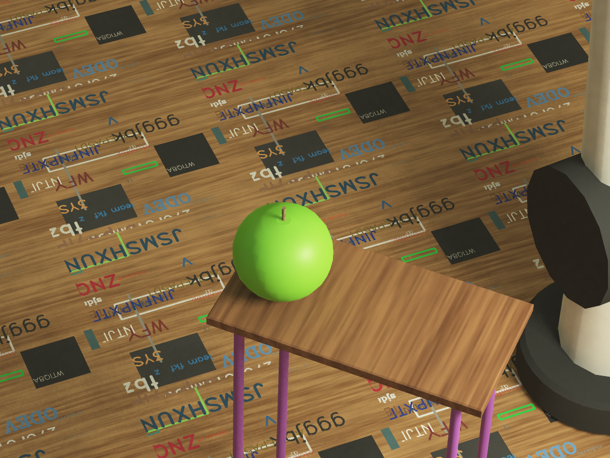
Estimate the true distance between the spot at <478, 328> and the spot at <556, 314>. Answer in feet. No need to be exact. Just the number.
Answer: 1
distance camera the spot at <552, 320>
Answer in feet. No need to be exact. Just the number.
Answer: 6
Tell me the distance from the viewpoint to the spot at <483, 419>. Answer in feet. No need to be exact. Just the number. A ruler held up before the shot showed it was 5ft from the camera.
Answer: 5
